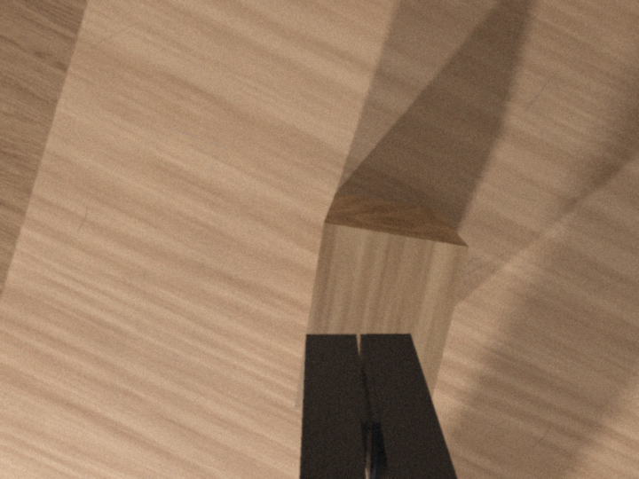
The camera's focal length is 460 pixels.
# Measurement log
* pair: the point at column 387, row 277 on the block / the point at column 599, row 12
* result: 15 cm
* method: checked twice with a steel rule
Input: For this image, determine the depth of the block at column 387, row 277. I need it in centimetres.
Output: The scene depth at the block at column 387, row 277 is 16 cm.
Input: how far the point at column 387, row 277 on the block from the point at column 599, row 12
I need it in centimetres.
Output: Between the point at column 387, row 277 on the block and the point at column 599, row 12, the distance is 15 cm.
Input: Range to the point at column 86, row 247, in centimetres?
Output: Seen from the camera, the point at column 86, row 247 lies at a depth of 24 cm.
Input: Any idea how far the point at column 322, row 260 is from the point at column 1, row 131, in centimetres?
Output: Straight-line distance, the point at column 322, row 260 to the point at column 1, row 131: 119 cm.
